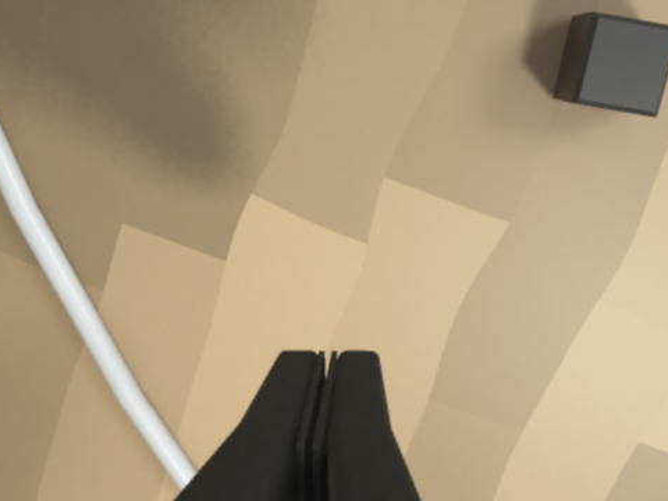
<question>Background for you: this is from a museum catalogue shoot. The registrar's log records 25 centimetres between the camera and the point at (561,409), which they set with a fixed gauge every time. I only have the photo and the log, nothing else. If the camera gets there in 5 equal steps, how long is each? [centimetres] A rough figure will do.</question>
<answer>5 centimetres</answer>
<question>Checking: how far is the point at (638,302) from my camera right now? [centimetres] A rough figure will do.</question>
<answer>24 centimetres</answer>
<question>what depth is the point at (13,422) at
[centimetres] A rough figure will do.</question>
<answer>27 centimetres</answer>
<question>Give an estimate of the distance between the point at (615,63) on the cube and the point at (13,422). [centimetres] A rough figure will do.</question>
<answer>24 centimetres</answer>
